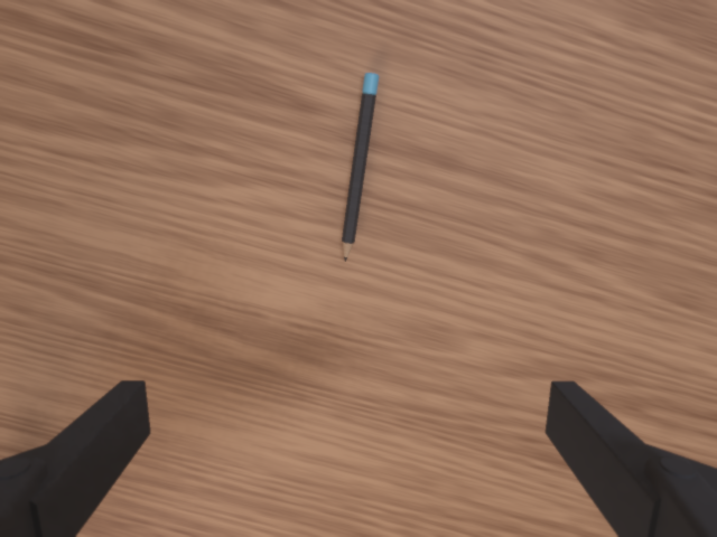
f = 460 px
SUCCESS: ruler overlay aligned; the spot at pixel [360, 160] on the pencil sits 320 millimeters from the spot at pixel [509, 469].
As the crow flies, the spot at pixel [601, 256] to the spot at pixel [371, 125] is 218 millimeters.
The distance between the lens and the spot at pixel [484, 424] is 428 millimeters.
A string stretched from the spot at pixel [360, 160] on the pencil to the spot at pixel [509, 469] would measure 320 millimeters.
